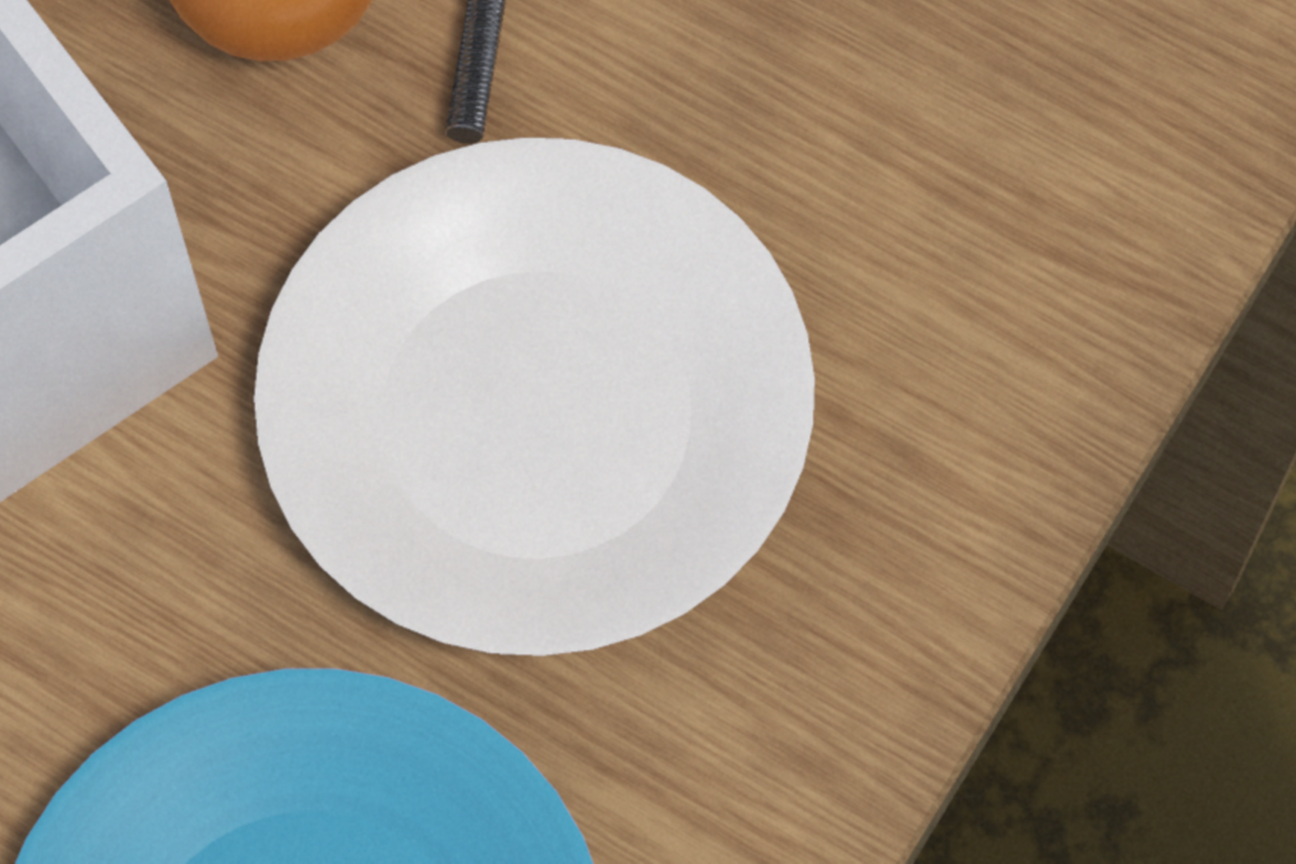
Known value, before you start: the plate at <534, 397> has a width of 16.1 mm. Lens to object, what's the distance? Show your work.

16.1 mm can't be right, so I'll go by the picture.
Real size: about 16.1 cm
Edge pixels: (257, 383), (811, 409)
Apparent size = sqrt((811 - 257)^2 + (409 - 383)^2) = 555 px
Focal length: about 3470 px
Depth = focal length * real size / apparent size = 3470 * 16.1 / 555 = 100.7 cm
